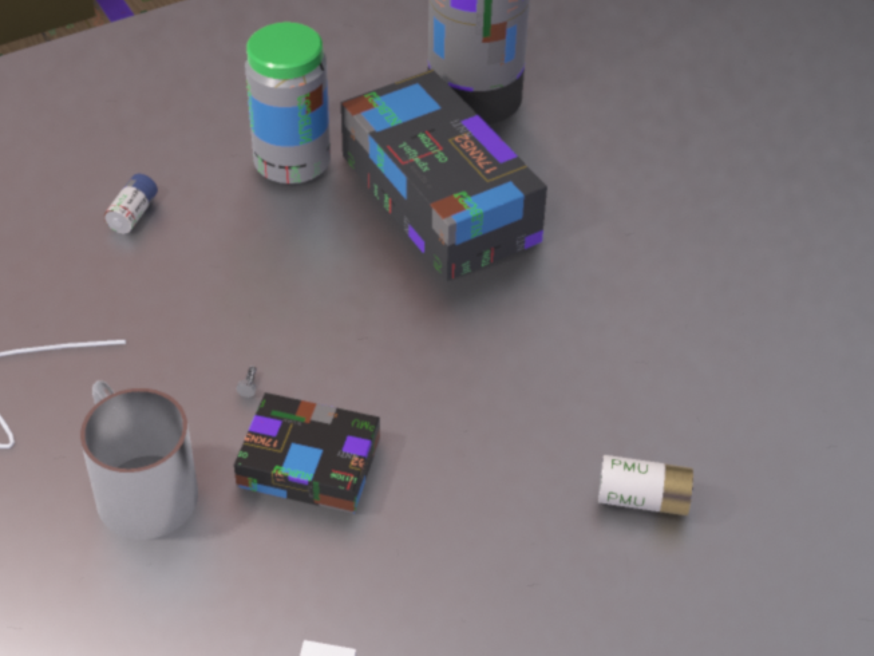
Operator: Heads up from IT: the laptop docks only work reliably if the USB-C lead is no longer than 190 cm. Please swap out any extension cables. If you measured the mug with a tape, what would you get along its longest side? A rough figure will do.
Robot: About 10 cm
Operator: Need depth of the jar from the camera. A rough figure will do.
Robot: About 120 cm
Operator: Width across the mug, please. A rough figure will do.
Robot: About 7 cm
